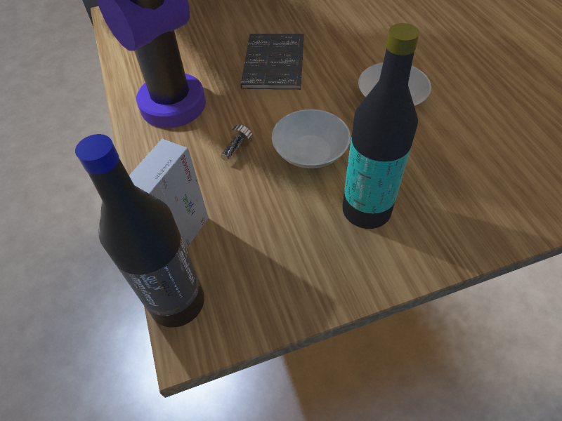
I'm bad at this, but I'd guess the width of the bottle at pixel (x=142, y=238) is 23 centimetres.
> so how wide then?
In reality, the bottle at pixel (x=142, y=238) is 7.4 centimetres wide.
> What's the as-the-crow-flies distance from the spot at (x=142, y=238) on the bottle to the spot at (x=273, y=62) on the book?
A string stretched from the spot at (x=142, y=238) on the bottle to the spot at (x=273, y=62) on the book would measure 58.2 centimetres.
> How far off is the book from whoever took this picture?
The distance between the lens and the book is 89.2 centimetres.
